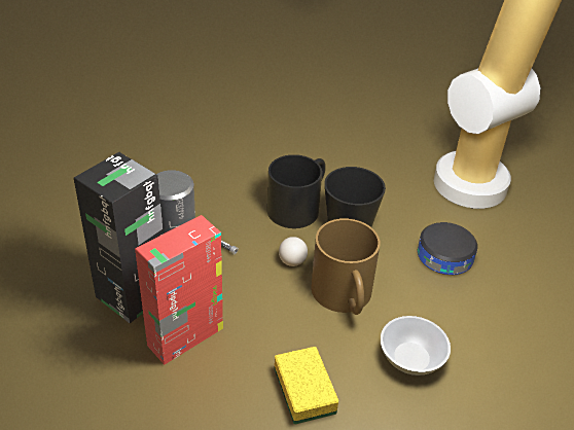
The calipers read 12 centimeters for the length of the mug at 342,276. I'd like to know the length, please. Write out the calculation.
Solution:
Physical span ~ 12.0 cm (given)
There's nothing to calculate: the length is 12.0 cm.
